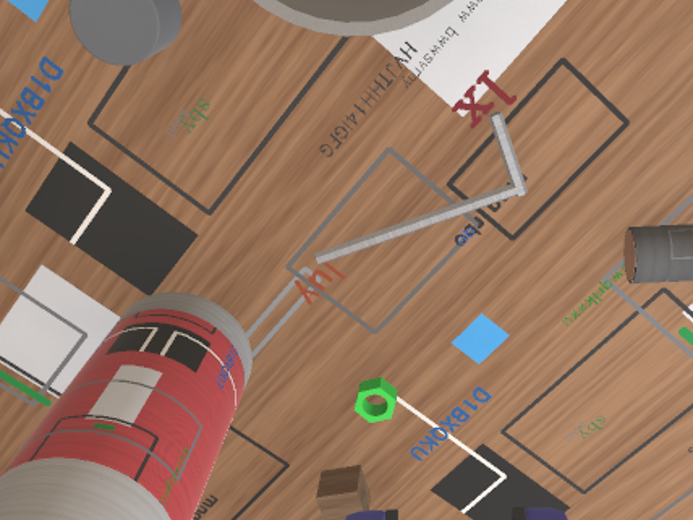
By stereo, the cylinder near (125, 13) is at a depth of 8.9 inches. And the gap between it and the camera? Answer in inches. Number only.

8.9

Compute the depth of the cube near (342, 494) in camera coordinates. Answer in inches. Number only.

11.6

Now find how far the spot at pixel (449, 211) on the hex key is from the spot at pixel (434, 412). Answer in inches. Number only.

3.2

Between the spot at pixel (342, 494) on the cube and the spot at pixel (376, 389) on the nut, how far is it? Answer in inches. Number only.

1.8

